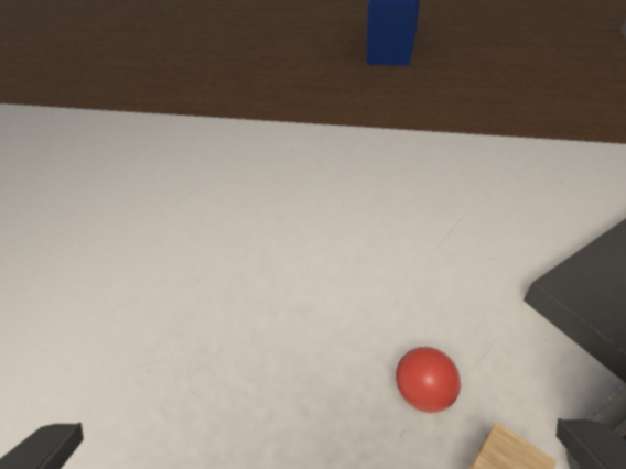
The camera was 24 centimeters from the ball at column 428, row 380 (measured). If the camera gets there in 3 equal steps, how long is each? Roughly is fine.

That would be 8 centimeters.

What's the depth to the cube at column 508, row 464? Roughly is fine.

21 centimeters from the camera.

